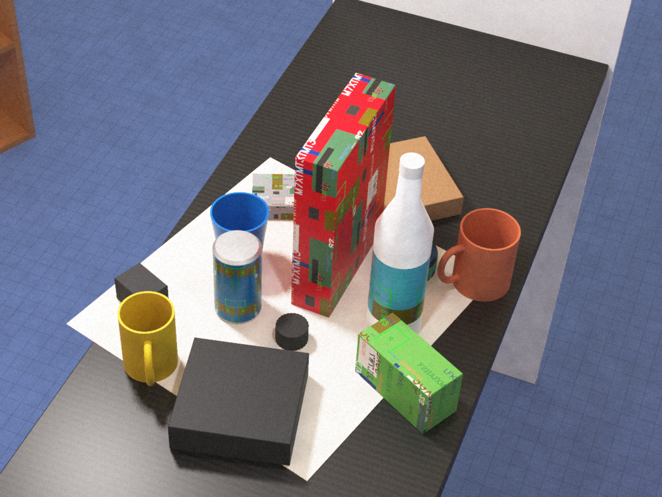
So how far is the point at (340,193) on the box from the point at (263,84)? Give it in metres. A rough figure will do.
The point at (340,193) on the box and the point at (263,84) are 2 metres apart.

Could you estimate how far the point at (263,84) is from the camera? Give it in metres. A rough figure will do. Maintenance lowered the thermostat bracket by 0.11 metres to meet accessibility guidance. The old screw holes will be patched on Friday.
Along the camera's viewing axis, the point at (263,84) is 3.5 metres out.

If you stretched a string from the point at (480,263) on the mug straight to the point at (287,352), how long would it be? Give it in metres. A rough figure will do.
A string stretched from the point at (480,263) on the mug to the point at (287,352) would measure 0.3 metres.

